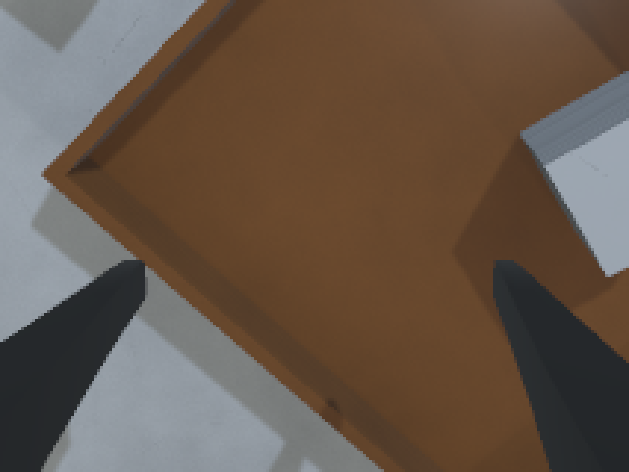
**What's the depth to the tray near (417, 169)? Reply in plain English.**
It's roughly 0.249 m from the lens.

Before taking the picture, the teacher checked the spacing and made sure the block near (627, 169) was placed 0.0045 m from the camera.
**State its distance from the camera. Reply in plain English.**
That 0.0045 m doesn't fit this picture. I'd estimate 0.206 m.

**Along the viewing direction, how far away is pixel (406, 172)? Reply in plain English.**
It's about 0.25 m away.

